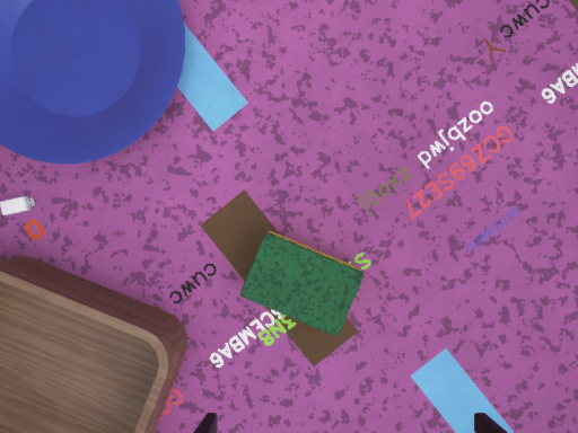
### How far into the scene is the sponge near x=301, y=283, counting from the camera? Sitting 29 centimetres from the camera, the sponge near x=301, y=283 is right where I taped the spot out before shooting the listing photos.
29 centimetres.

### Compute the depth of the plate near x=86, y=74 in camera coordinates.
31.9 centimetres.

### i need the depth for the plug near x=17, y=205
31.9 centimetres.

